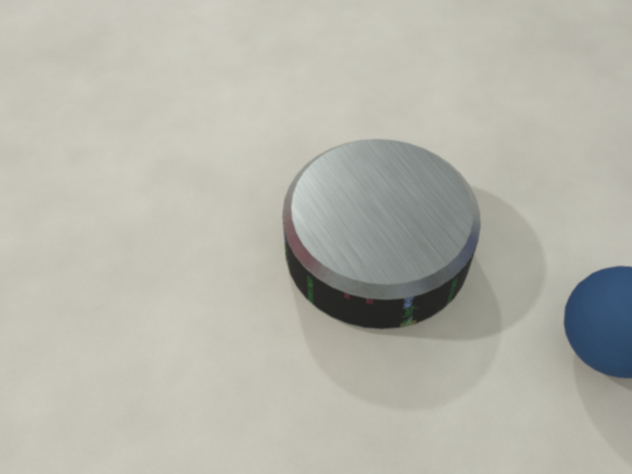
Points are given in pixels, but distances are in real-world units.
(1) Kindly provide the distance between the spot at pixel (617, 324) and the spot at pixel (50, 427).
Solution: 224 millimeters
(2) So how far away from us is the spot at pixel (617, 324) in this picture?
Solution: 265 millimeters
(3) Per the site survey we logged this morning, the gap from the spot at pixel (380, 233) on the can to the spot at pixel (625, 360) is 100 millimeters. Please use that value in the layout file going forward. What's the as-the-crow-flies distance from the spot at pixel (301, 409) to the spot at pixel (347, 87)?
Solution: 178 millimeters
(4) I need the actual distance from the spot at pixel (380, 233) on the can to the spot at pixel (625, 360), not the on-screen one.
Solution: 100 millimeters
